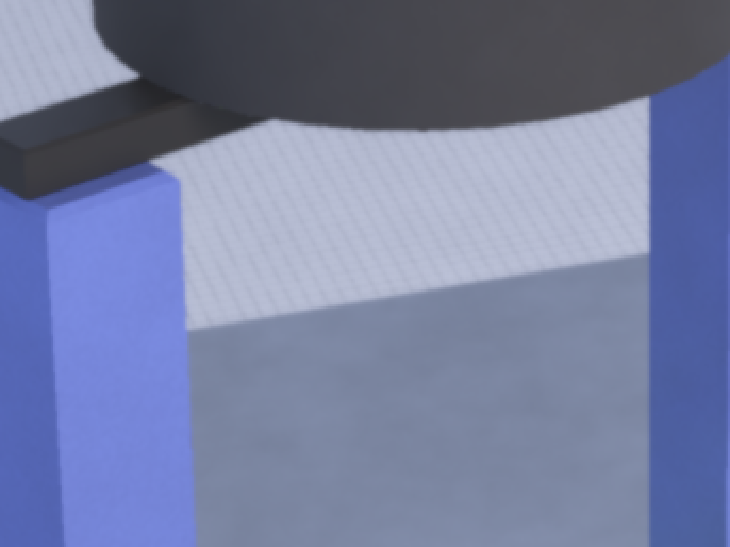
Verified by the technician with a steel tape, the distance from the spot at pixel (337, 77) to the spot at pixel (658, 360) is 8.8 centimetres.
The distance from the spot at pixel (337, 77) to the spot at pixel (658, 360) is 8.8 centimetres.
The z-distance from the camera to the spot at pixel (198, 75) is 45.4 centimetres.
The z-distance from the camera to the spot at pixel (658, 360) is 52.3 centimetres.
